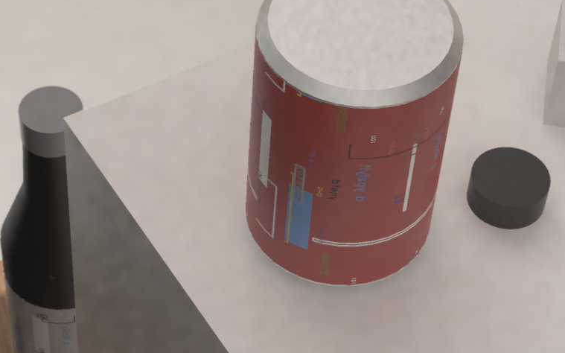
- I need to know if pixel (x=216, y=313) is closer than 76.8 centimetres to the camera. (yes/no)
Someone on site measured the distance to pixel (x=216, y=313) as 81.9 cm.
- no
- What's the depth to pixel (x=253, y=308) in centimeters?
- 82.3 centimetres
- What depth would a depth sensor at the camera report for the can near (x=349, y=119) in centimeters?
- 73.9 centimetres
